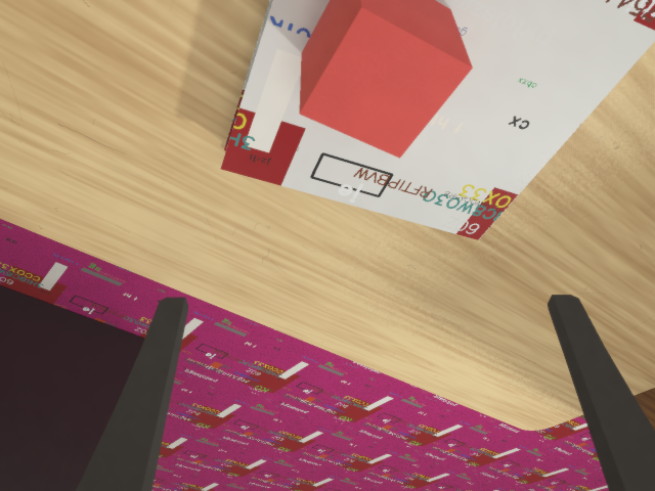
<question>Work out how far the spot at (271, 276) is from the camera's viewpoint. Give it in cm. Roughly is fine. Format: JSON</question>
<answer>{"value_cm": 29}</answer>
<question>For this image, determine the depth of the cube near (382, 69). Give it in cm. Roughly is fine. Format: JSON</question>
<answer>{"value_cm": 15}</answer>
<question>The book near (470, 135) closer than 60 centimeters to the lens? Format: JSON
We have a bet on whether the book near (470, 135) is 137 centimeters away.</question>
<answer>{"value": true}</answer>
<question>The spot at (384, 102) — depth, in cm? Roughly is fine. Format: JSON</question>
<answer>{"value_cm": 15}</answer>
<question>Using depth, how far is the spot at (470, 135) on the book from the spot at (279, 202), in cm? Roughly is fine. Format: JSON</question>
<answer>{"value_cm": 9}</answer>
